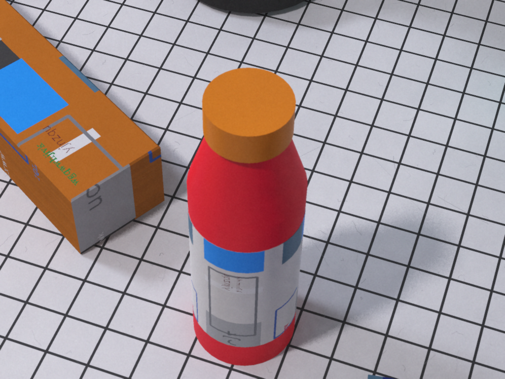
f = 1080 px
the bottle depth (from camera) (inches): 14.2
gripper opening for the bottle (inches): 1.6
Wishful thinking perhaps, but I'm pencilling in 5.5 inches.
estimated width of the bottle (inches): 1.6
